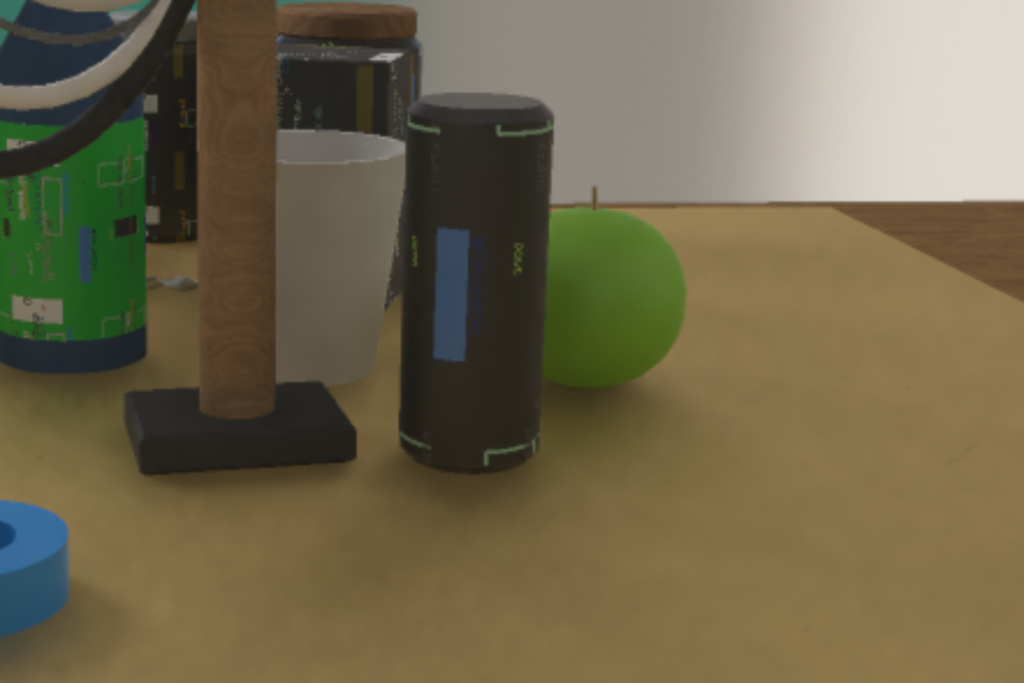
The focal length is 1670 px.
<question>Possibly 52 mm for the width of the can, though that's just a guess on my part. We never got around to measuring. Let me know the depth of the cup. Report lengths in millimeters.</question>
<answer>around 686 mm</answer>
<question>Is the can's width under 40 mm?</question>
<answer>no</answer>
